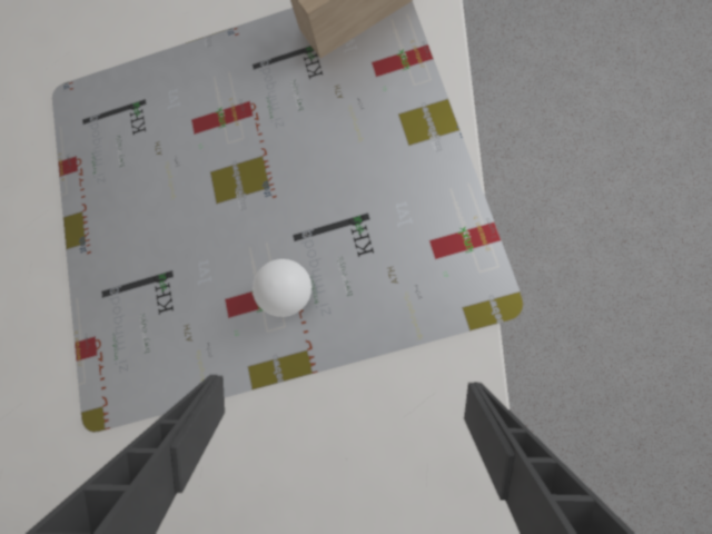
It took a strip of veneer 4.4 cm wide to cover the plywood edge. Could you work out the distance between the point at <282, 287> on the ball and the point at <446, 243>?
That's roughly 13.2 cm.

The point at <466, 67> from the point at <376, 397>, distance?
It's about 28.5 cm.

